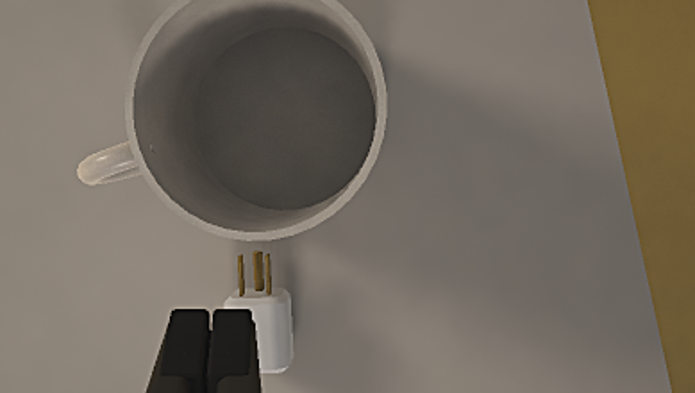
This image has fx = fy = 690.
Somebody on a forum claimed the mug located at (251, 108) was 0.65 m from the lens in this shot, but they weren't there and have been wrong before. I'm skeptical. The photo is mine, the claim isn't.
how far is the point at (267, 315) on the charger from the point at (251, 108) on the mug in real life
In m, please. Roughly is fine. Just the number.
0.1

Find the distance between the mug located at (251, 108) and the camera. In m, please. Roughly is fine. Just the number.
0.32

